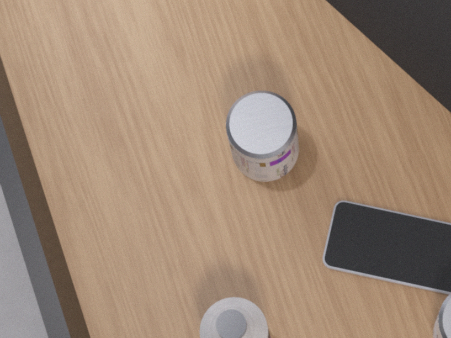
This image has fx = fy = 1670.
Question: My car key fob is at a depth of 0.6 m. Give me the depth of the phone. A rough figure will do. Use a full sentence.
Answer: The phone is at a depth of 1.8 m.

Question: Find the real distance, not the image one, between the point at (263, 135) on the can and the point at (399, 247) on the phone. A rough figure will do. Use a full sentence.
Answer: The direct distance between the point at (263, 135) on the can and the point at (399, 247) on the phone works out to 0.2 m.

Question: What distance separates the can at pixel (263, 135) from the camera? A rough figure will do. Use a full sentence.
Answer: The can at pixel (263, 135) sits 1.7 m from the camera.

